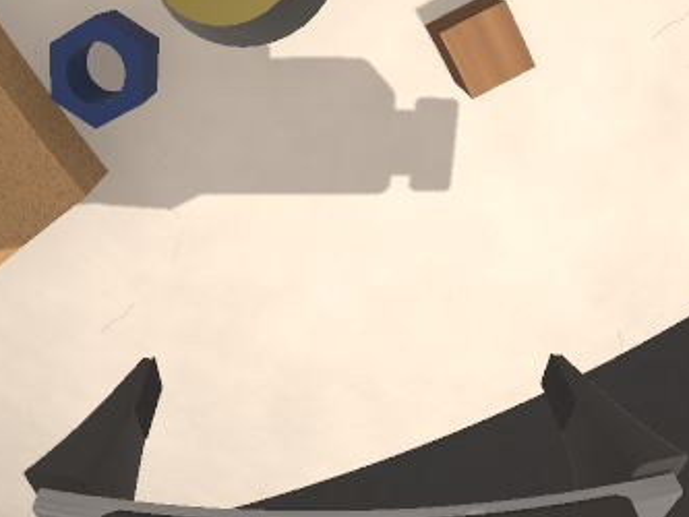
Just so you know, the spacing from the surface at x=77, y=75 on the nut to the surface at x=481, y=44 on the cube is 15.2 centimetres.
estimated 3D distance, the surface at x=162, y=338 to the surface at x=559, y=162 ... 21.4 centimetres
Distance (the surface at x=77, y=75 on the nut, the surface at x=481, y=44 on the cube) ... 15.2 centimetres
